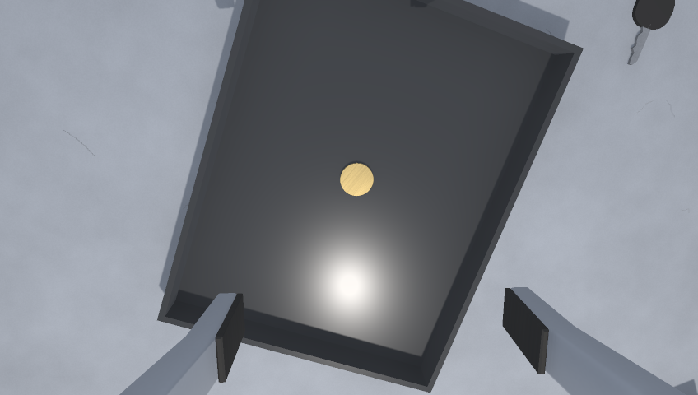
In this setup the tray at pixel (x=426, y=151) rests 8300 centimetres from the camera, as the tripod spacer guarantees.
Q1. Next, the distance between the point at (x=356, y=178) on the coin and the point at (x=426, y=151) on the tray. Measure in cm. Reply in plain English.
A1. Roughly 5 centimetres.

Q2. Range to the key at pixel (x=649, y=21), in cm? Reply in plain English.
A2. 28.7 centimetres, roughly.

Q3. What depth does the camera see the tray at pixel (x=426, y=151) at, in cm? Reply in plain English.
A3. Roughly 30 centimetres. The 8300 centimetres figure must have the wrong number or unit.

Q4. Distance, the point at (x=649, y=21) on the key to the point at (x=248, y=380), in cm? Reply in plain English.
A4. That's roughly 36.8 centimetres.

